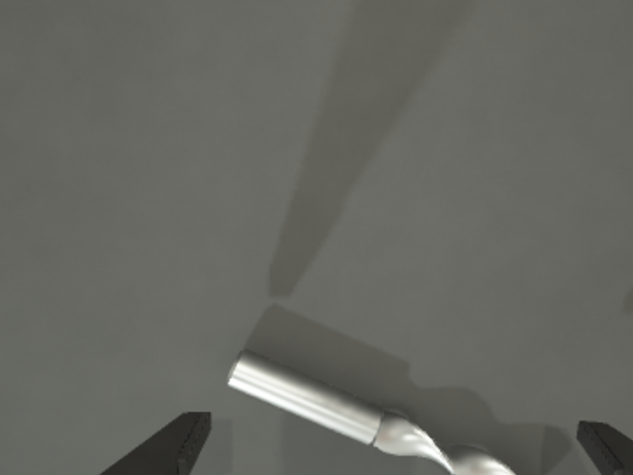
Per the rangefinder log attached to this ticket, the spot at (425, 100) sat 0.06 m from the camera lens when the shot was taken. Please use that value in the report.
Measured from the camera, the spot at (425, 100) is 0.06 m away.
